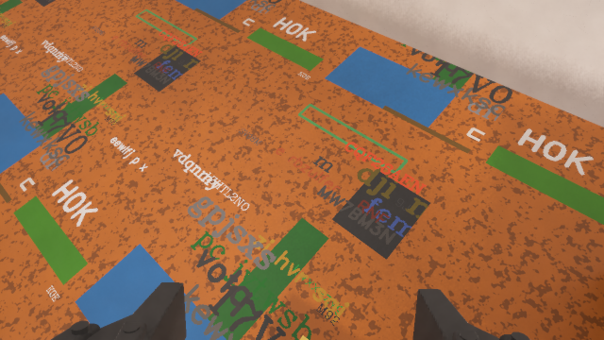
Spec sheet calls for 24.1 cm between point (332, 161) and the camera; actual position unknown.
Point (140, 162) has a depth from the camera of 29.6 cm.
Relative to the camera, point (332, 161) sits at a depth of 27.4 cm.
